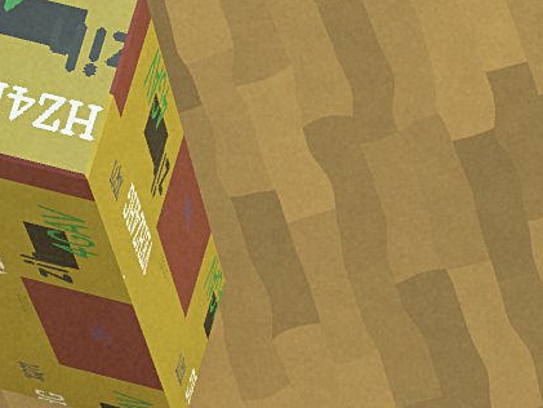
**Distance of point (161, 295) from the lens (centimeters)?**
89 centimetres

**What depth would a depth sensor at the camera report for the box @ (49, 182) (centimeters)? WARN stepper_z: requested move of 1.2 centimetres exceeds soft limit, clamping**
79 centimetres

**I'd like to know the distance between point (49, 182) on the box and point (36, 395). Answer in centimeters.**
18 centimetres

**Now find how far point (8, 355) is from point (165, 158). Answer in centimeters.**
10 centimetres

